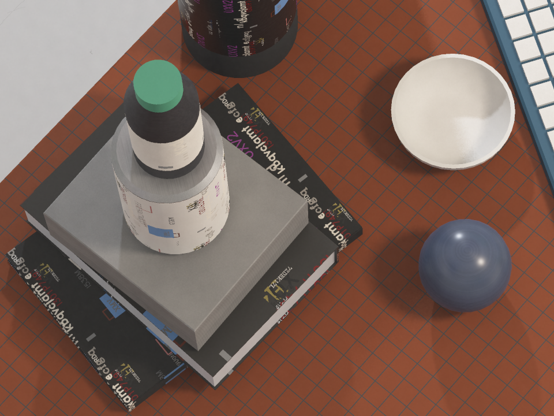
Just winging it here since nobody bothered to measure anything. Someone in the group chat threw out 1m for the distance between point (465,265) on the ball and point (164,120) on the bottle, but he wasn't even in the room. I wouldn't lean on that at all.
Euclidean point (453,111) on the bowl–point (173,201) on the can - 0.3m.
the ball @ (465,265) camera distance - 1.8m.
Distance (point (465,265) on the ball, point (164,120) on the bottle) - 0.3m.
